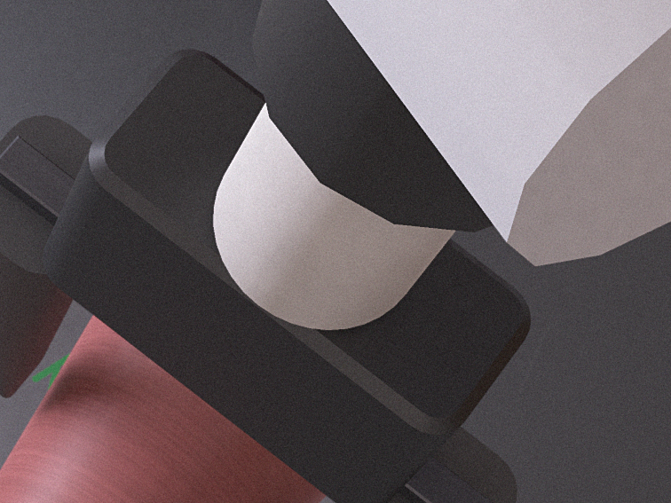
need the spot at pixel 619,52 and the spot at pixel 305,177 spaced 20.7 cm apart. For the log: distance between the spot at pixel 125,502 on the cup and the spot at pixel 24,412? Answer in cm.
87.3
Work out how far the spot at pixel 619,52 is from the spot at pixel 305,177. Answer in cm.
13.1
